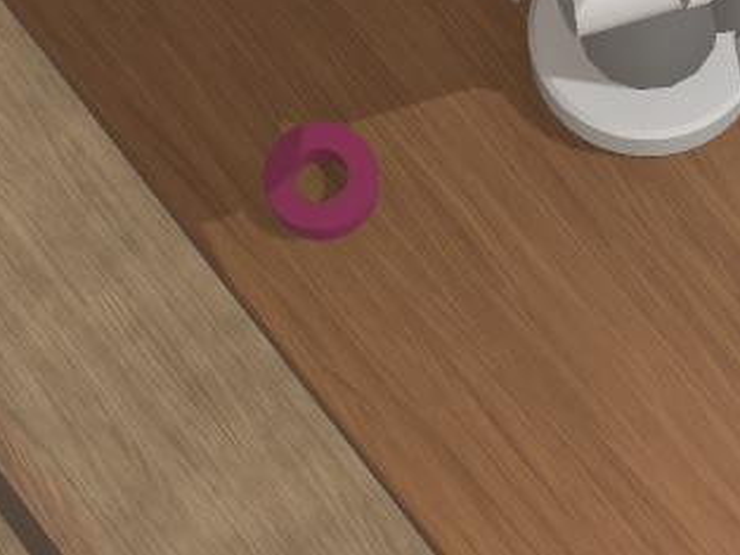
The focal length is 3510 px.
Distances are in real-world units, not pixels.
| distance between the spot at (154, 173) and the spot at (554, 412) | 0.27m |
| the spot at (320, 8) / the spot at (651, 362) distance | 0.29m |
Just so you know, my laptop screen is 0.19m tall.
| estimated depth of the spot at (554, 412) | 1.94m |
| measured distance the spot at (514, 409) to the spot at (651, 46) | 0.22m |
